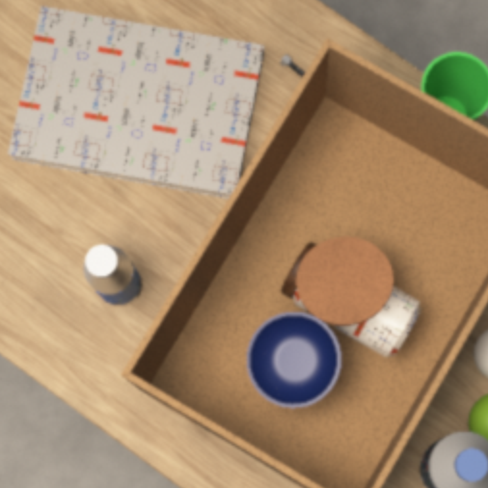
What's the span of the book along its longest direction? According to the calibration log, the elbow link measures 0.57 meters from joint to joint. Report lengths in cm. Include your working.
Depth: about 149.1 cm
Endpoints: (24, 82), (249, 122)
Apparent size = sqrt((249 - 24)^2 + (122 - 82)^2) = 229 px
Focal length: about 1390 px
Real size = depth * apparent size / focal length = 149.1 * 229 / 1390 = 24.6 cm
